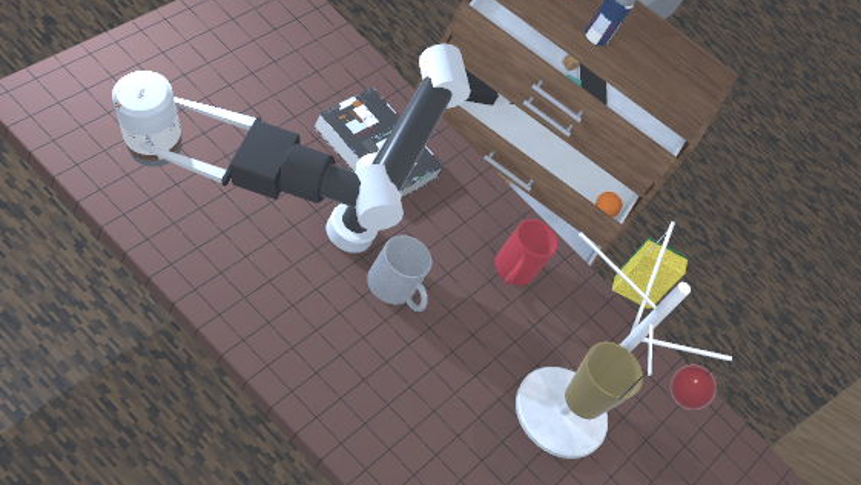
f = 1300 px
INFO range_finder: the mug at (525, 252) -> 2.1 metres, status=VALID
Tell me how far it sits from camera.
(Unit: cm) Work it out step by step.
Depth ≈ 210.0 cm, as given
No estimate is needed, so the answer is 210.0 cm.
